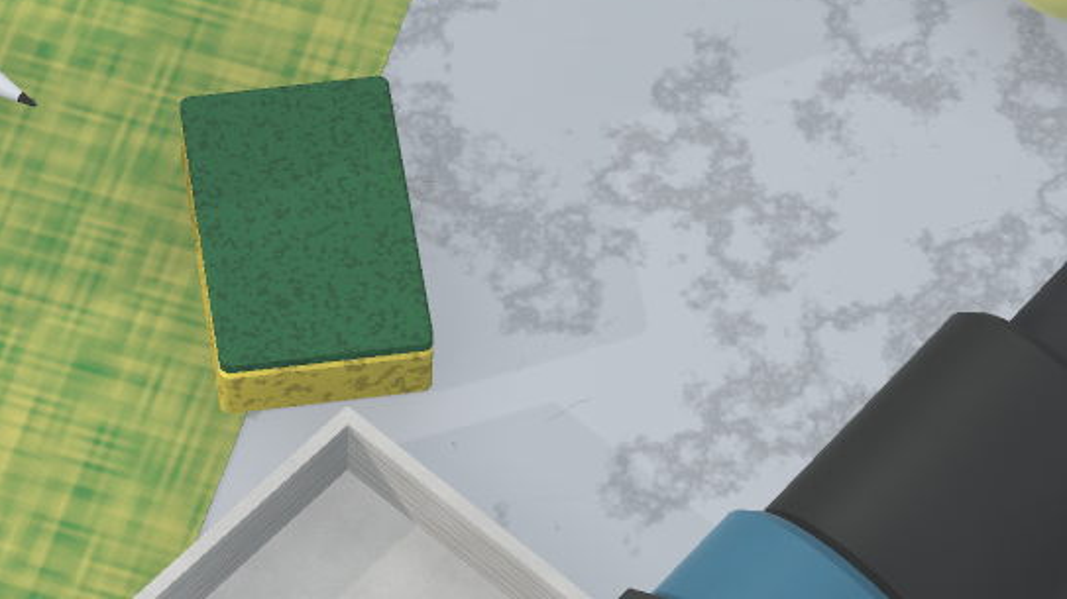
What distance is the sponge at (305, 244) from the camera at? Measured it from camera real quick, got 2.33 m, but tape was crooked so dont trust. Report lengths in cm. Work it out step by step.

True span: about 6.8 cm
Edges: (197, 260), (413, 227)
Span in pixels = sqrt((413 - 197)^2 + (260 - 227)^2) = 219 px
Focal length: about 6700 px
Distance from the camera = focal length * true span / span in pixels = 6700 * 6.8 / 219 = 208.0 cm
